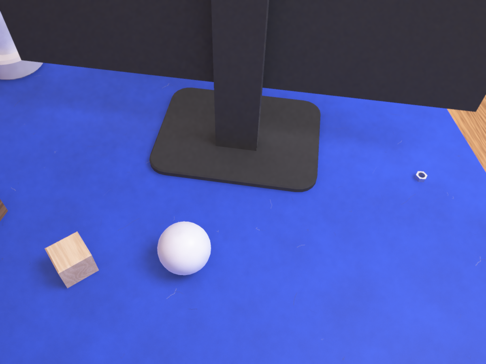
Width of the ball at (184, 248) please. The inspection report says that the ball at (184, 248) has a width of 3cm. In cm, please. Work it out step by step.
Actual size = 3.0 cm (as stated)
There's nothing to calculate: the width is 3.0 cm.
